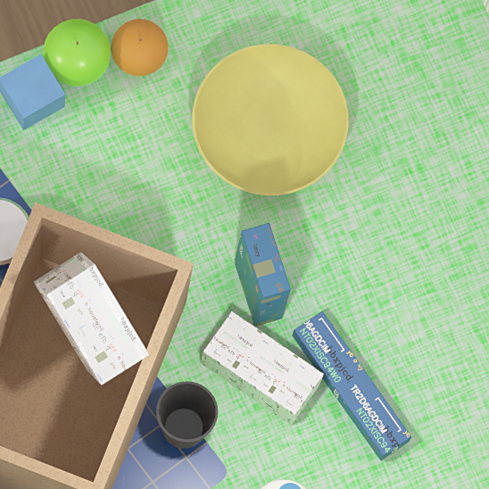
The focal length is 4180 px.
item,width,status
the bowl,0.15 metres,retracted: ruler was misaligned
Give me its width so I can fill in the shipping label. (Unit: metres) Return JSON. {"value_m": 0.19}
